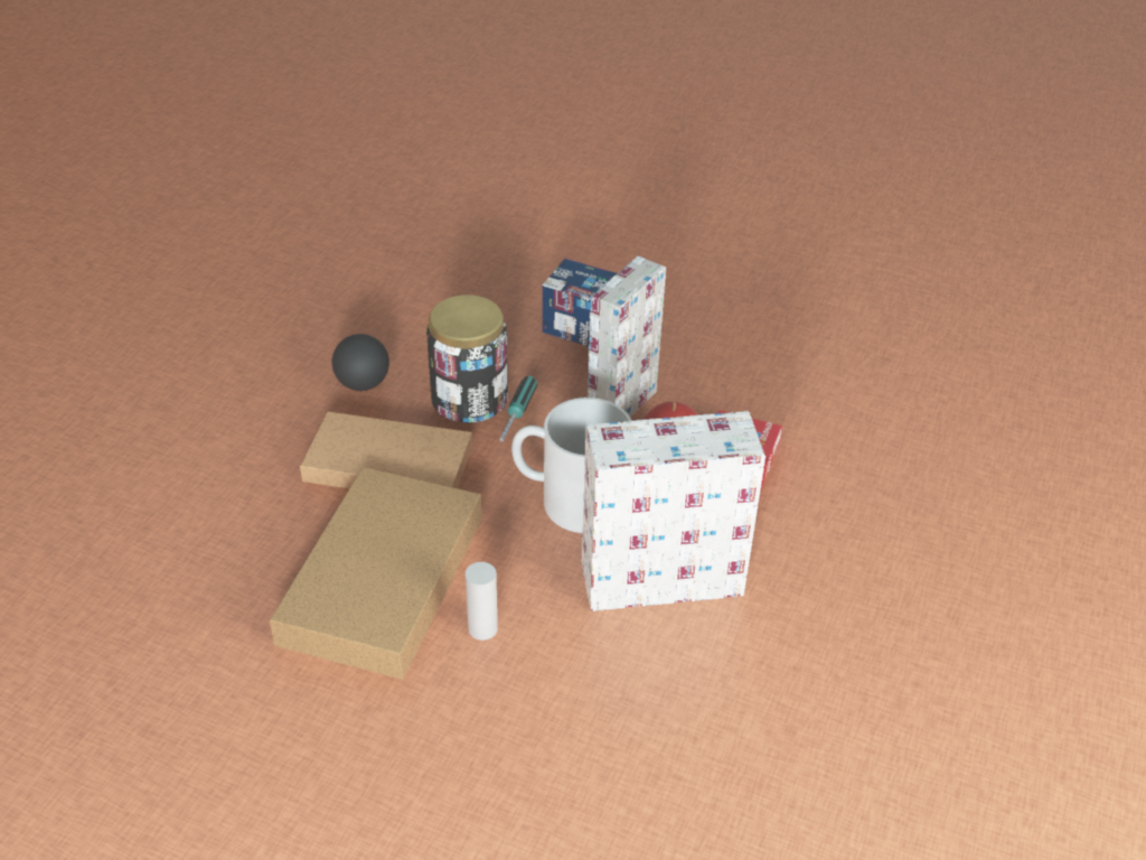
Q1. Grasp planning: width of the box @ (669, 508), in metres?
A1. 0.16 m

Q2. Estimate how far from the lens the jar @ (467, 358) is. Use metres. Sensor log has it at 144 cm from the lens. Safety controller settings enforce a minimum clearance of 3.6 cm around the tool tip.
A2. 1.44 m

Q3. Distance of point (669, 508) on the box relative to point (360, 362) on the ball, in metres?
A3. 0.45 m

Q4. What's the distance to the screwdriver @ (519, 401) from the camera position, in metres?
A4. 1.51 m

